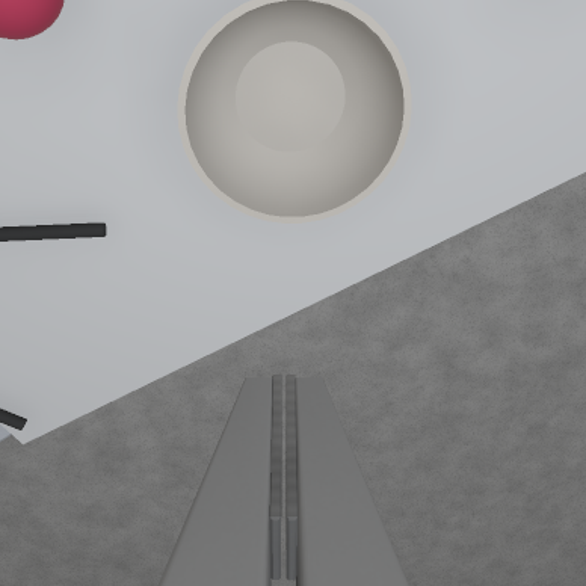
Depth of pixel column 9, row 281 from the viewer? Around 29.5 cm
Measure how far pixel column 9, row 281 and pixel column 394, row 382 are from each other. Around 99.6 cm
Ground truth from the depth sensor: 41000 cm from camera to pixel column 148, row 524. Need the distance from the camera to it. About 139.5 cm, going by the photo. Is 41000 cm a typo?
